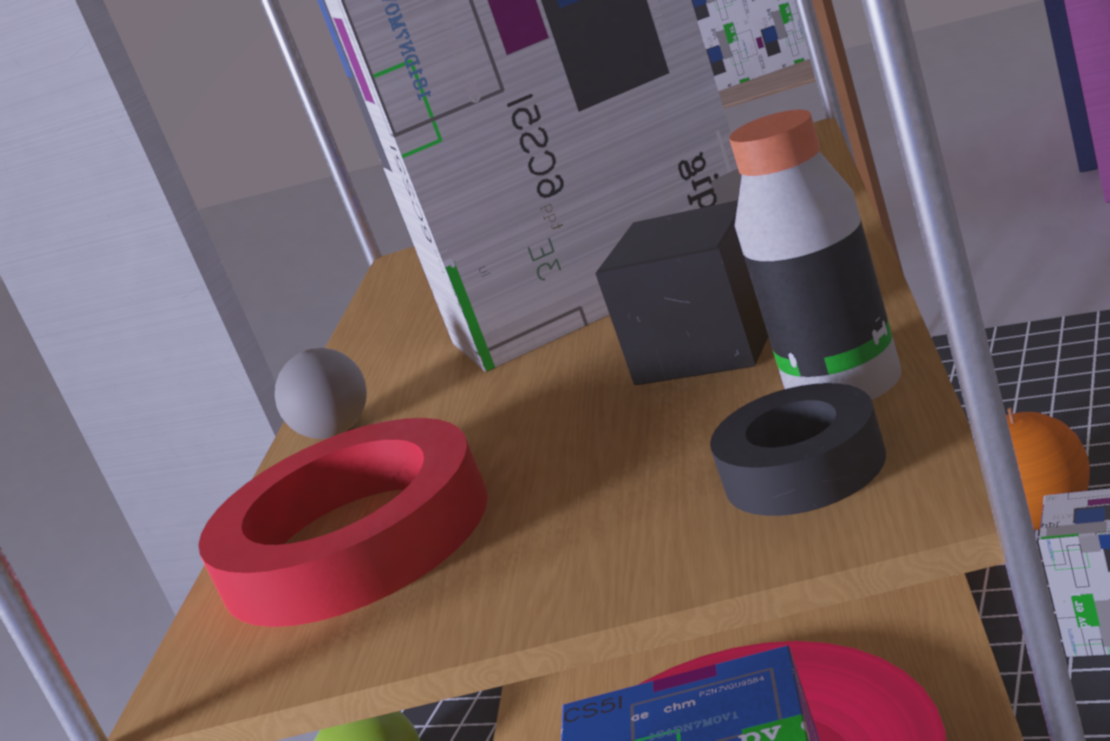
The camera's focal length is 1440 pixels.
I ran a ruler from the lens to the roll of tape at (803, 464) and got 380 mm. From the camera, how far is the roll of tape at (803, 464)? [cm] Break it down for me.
Depth: about 38.0 cm (your figure)
There's nothing to calculate: the depth is 38.0 cm.
